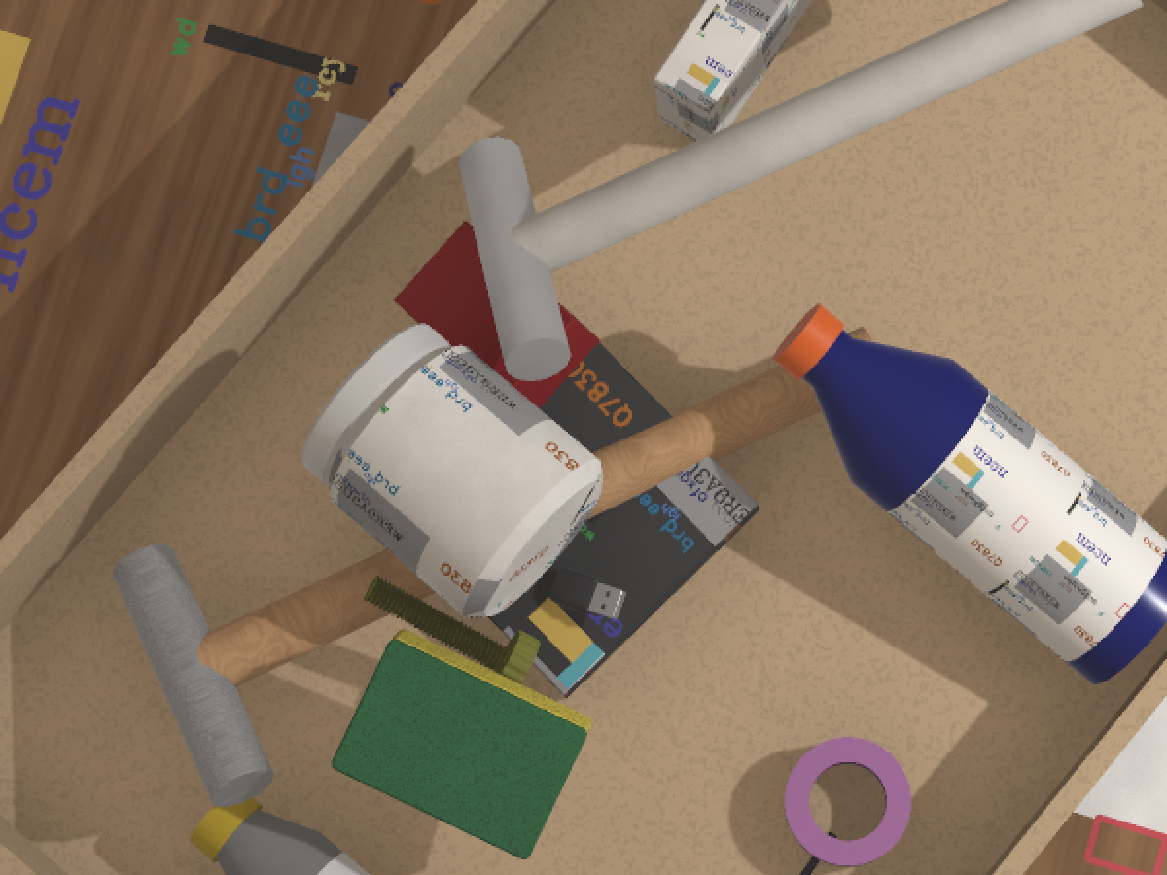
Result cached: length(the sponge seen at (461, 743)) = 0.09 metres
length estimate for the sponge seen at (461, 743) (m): 0.09
